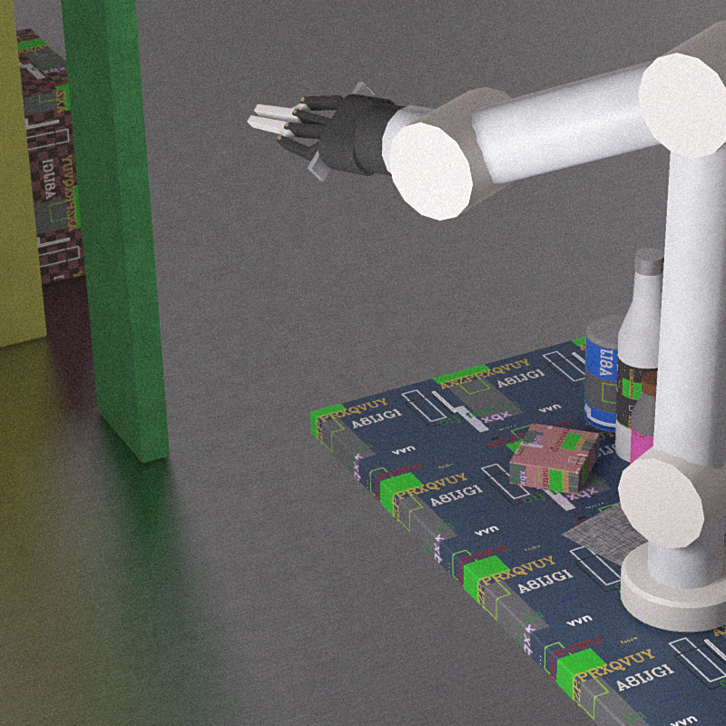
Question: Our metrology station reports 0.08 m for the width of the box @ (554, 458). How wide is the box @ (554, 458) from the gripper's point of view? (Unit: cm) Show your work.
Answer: Real size: about 8.0 cm, as given
No estimate is needed, so the answer is 8.0 cm.
